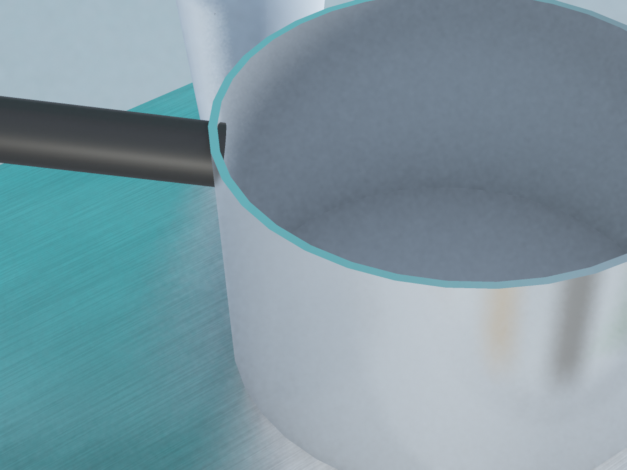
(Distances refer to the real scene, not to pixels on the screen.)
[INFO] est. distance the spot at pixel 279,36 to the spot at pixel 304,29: 0.5 in
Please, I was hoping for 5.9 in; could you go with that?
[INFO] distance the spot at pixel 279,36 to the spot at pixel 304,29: 0.5 in
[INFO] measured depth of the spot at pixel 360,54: 21.2 in
